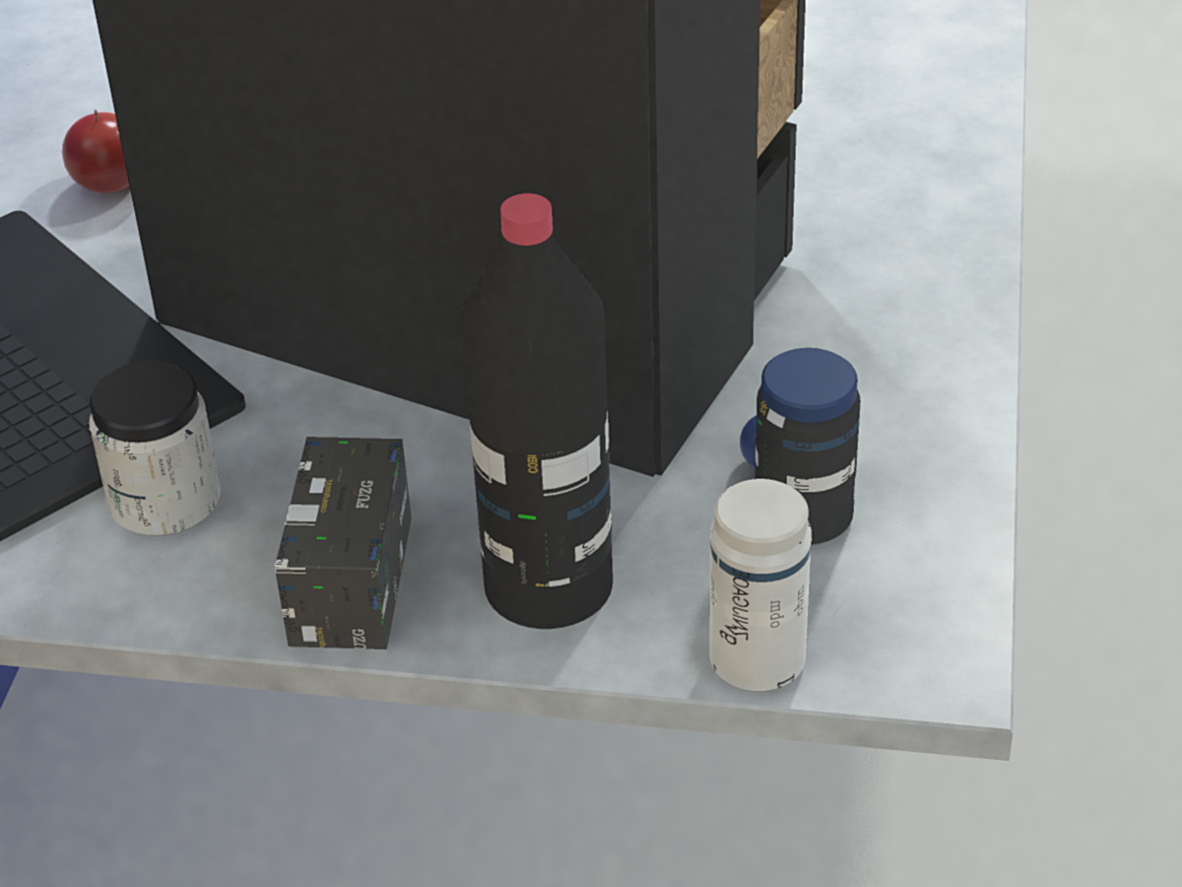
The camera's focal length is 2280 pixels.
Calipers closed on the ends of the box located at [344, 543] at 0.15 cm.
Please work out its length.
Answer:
I think there's been a mix-up: it looks like 0.15m, not 0.15 cm.
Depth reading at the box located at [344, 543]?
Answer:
Approx. 1.47m
